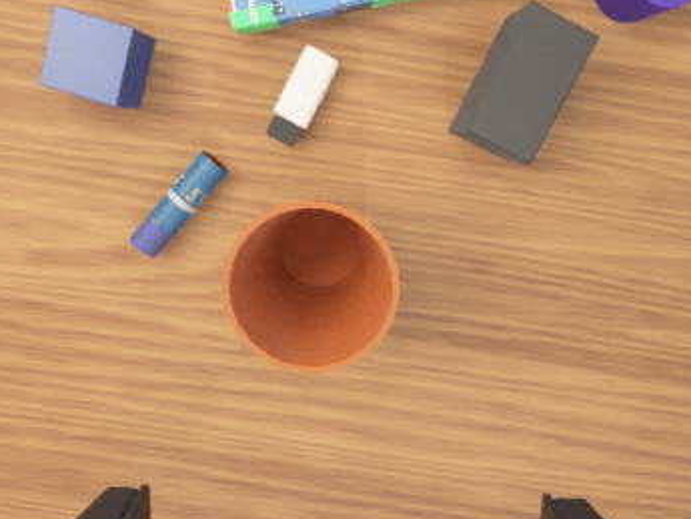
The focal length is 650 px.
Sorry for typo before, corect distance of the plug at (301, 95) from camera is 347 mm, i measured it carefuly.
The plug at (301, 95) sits 347 mm from the camera.
